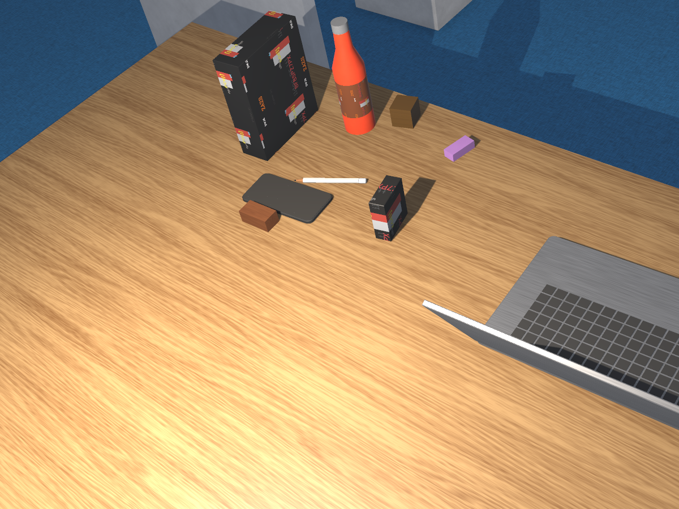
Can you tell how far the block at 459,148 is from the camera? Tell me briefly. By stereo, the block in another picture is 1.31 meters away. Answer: I'd say 1.64 meters.
